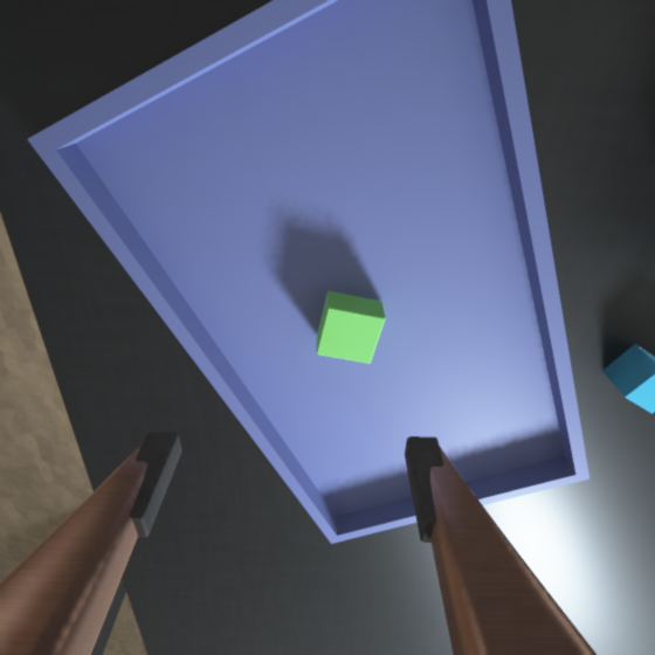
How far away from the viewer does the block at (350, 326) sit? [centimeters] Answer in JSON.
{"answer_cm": 22.2}
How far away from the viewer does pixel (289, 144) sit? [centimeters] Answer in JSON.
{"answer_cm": 19.2}
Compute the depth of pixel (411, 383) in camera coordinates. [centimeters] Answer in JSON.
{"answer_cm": 26.6}
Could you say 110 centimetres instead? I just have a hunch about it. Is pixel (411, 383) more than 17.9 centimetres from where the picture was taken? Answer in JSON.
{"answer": true}
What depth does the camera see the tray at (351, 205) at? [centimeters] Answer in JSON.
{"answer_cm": 20.7}
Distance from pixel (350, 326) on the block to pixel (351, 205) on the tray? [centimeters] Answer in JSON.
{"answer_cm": 6.1}
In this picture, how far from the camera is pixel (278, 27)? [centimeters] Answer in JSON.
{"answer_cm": 15.5}
